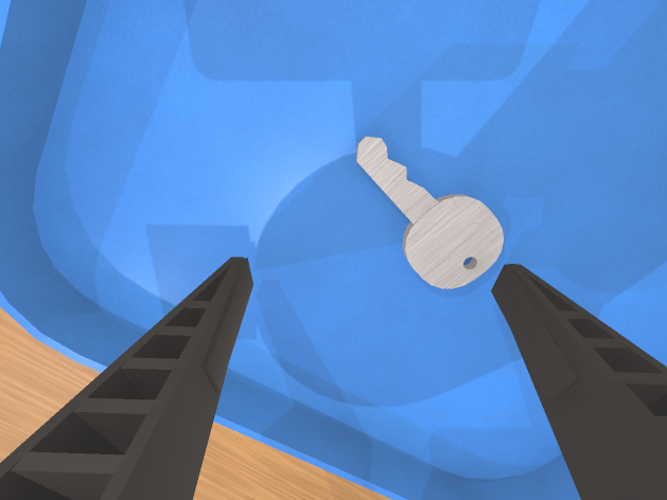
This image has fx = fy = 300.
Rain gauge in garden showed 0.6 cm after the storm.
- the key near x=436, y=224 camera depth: 8.4 cm
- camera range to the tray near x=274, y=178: 8.3 cm
